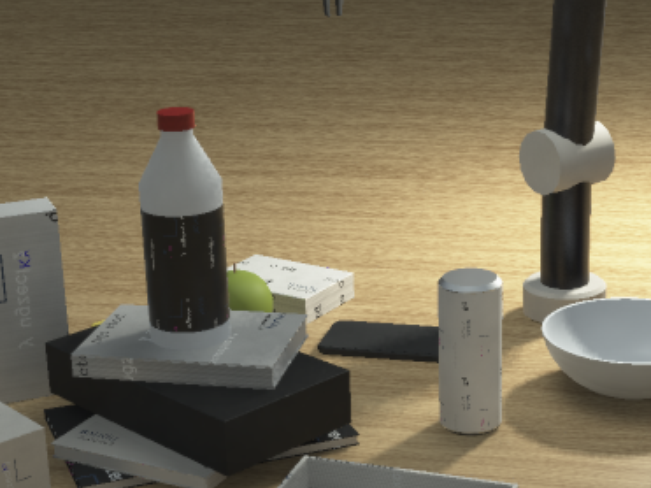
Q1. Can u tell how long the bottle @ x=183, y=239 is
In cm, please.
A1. The true length of the bottle @ x=183, y=239, not its pixel size, is 20 cm.

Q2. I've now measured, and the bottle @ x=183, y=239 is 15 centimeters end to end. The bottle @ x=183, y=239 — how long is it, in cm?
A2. The span of the bottle @ x=183, y=239 along its longest direction is 15 cm.

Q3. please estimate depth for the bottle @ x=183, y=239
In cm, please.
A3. The distance between the lens and the bottle @ x=183, y=239 is 96 cm.

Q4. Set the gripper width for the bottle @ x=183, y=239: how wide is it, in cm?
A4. In reality, the bottle @ x=183, y=239 is 5 cm wide.

